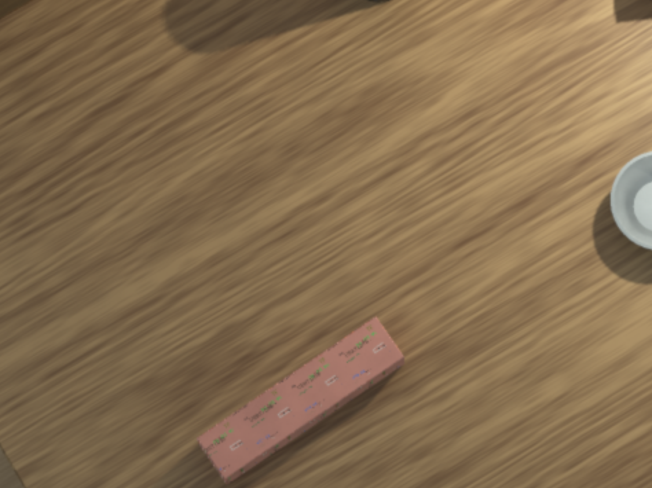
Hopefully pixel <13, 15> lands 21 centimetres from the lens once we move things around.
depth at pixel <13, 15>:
370 centimetres
